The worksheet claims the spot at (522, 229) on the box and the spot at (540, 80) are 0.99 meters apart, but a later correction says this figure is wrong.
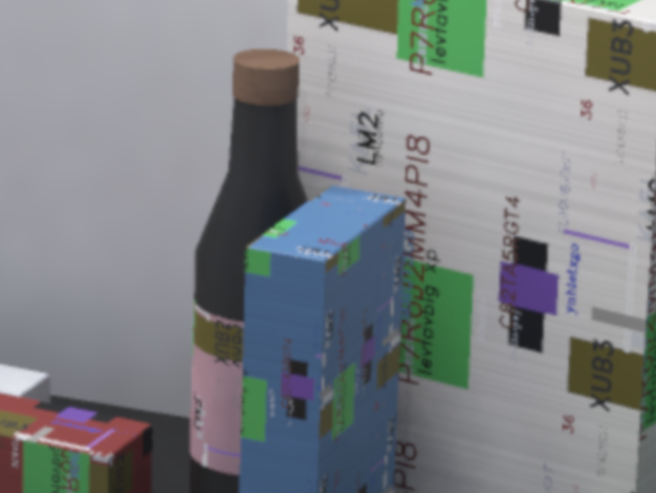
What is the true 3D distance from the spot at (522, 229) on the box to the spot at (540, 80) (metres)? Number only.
0.07
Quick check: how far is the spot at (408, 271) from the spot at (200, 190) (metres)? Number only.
0.16
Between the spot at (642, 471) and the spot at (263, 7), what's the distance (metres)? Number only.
0.3
